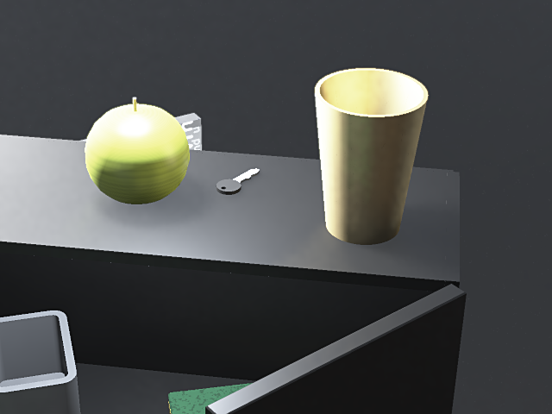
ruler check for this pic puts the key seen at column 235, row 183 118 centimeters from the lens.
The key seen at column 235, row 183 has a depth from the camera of 118 centimeters.
